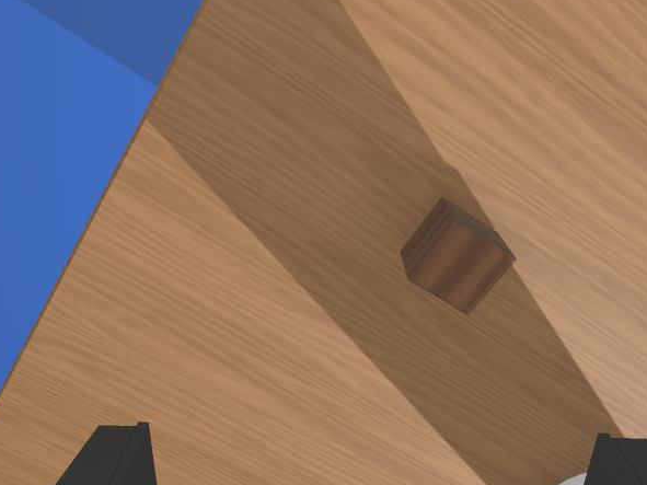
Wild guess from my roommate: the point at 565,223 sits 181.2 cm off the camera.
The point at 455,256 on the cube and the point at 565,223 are 6.3 cm apart.
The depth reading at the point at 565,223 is 24.4 cm.
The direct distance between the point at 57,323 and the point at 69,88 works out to 101.1 cm.
